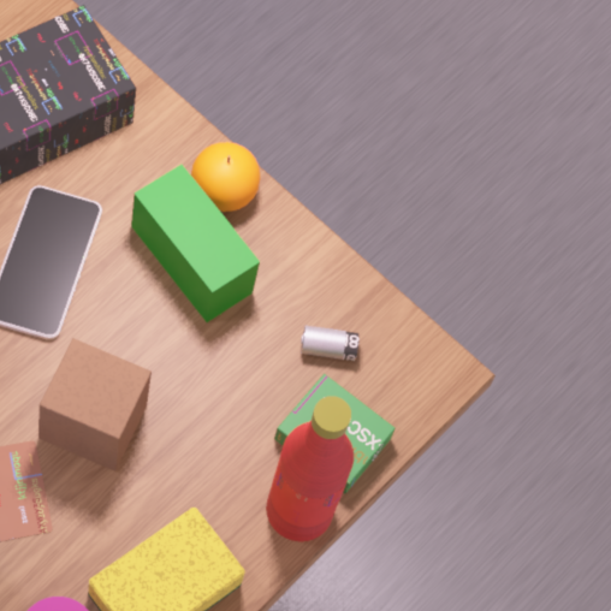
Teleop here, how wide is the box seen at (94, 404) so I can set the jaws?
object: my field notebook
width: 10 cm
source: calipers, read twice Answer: roughly 8 cm
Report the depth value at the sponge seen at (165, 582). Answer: roughly 183 cm
